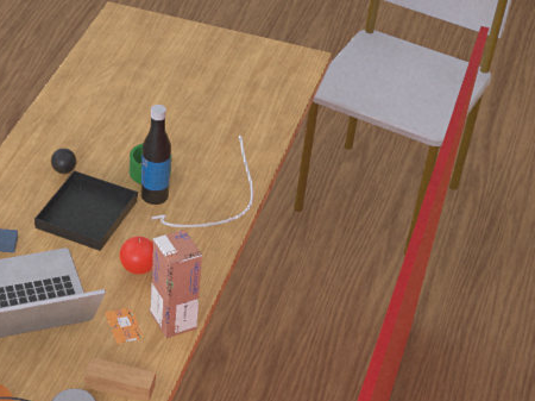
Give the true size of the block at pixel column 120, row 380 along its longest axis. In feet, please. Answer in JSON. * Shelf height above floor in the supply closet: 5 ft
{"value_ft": 0.4}
